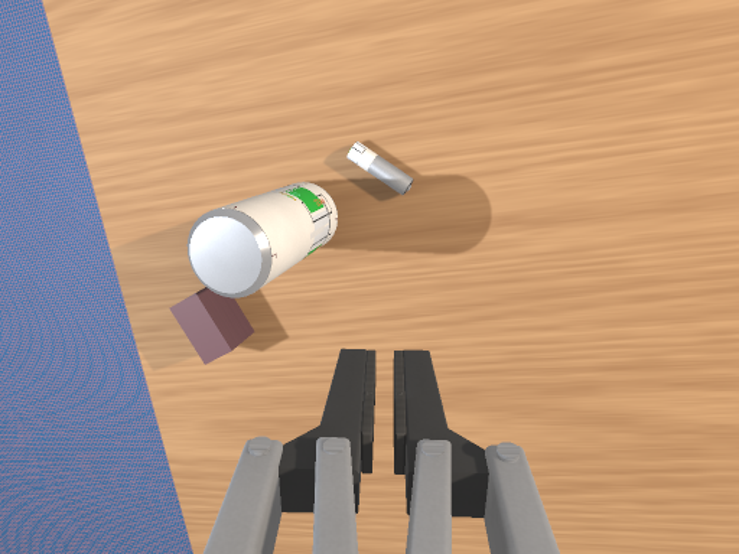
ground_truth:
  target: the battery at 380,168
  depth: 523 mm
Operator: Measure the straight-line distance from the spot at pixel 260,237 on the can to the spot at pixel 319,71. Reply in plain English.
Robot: 209 mm
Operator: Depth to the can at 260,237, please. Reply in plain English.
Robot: 405 mm.
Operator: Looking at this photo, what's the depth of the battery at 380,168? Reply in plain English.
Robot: No need to estimate: it's 523 mm.
